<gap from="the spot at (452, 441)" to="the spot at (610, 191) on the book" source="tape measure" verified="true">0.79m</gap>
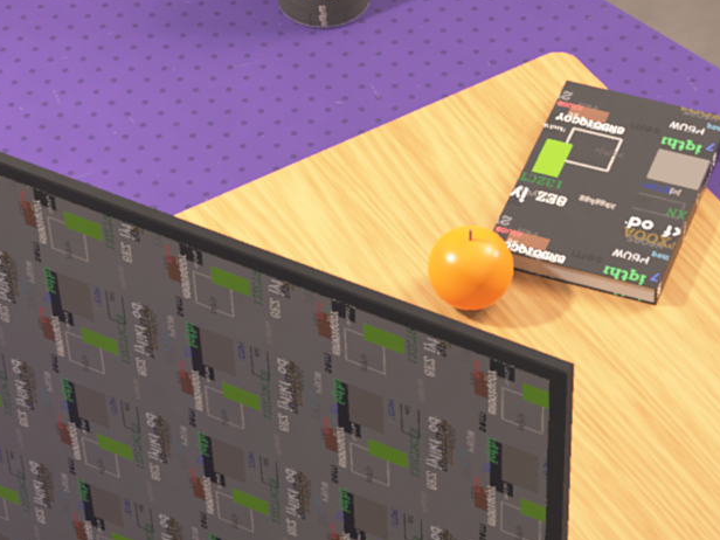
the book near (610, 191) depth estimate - 2.34m.
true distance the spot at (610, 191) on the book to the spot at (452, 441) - 0.79m.
